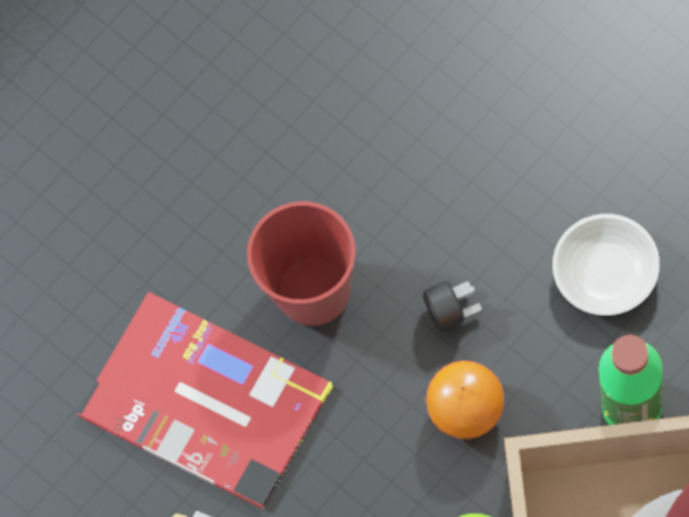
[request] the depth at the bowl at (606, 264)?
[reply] 3 metres
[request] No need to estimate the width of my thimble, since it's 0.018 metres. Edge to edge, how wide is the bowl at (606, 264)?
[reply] 0.09 metres
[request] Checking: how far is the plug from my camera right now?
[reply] 2.95 metres
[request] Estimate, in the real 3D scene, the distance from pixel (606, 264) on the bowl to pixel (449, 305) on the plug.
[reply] 0.15 metres
